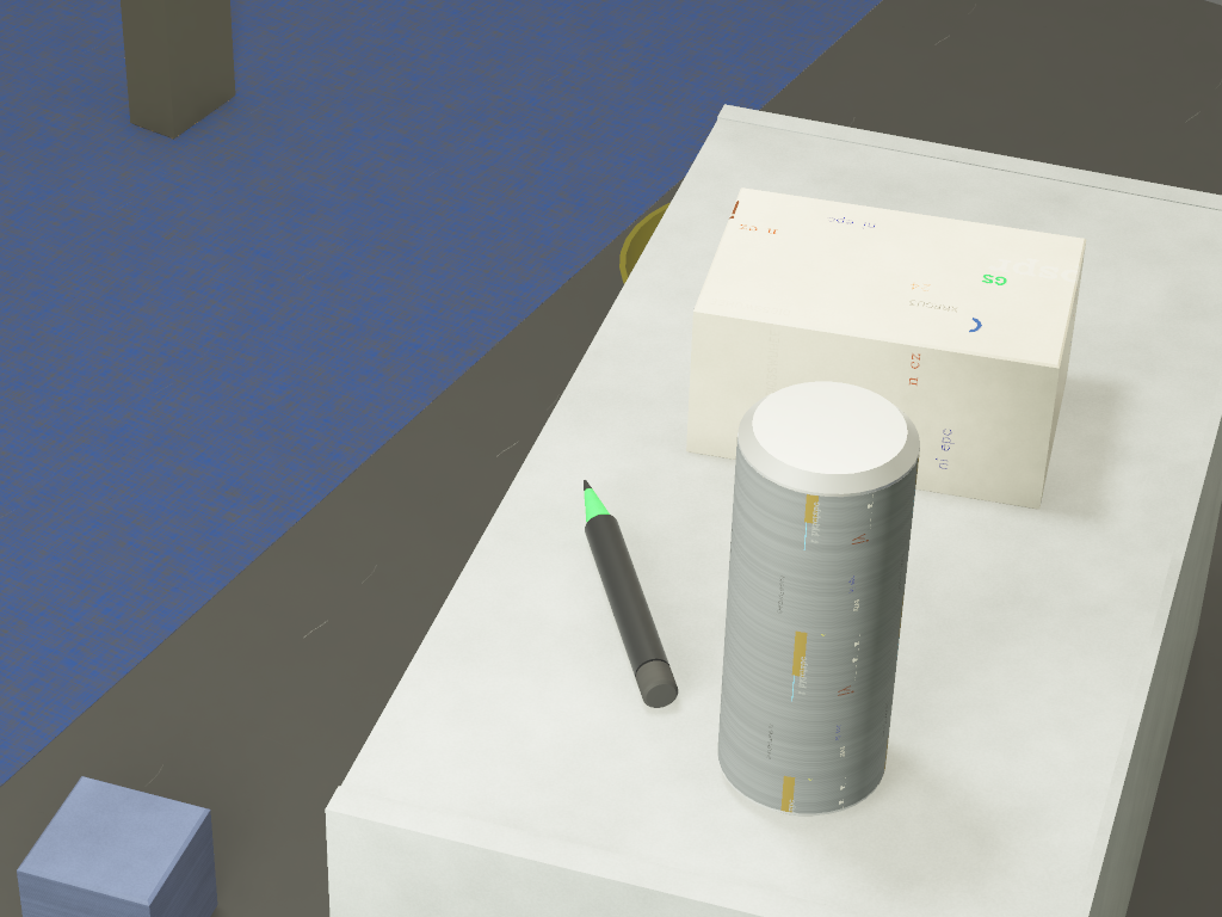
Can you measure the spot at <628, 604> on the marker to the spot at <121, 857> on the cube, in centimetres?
26.5 cm
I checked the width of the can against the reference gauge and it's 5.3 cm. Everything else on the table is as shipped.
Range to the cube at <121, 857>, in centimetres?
118.4 cm
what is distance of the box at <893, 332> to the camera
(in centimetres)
107.1 cm
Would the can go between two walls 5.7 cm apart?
yes
